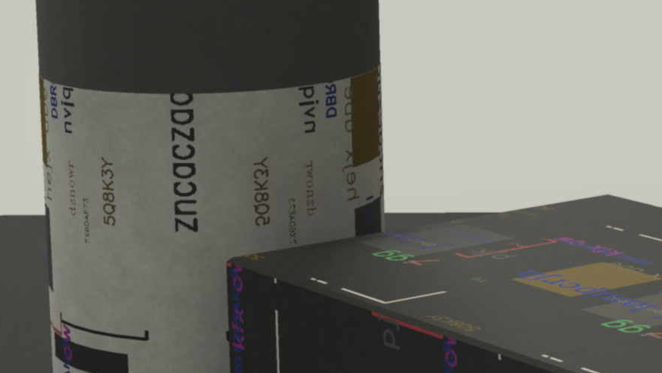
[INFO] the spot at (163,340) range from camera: 49.2 cm
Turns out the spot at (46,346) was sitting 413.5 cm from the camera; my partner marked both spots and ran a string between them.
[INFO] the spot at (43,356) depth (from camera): 407.3 cm
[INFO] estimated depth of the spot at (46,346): 413.5 cm
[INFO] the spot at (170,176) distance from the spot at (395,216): 454.6 cm
